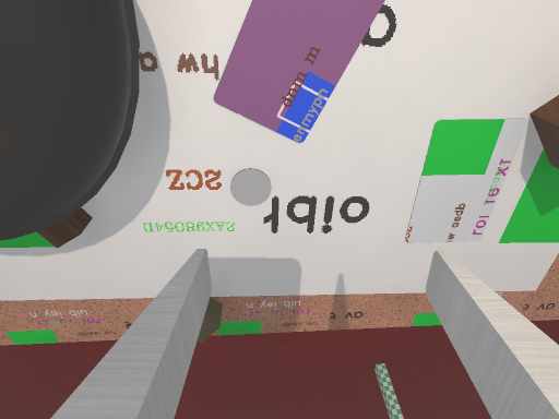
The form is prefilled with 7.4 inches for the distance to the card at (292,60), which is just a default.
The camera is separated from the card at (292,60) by 6.6 inches.
